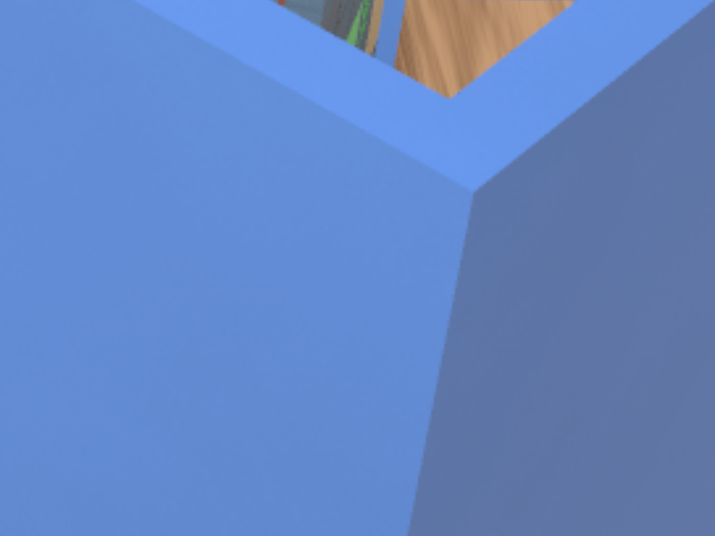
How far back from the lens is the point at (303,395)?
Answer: 23.4 in.
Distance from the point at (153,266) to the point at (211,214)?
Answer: 0.5 in.
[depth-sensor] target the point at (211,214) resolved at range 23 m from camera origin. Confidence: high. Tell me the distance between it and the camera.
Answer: About 23.1 in, going by the photo. Is 23 m a typo?
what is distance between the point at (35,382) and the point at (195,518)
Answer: 1 in.
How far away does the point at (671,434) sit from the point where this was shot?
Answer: 25.7 in.
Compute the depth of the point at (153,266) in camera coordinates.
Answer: 23.5 in.
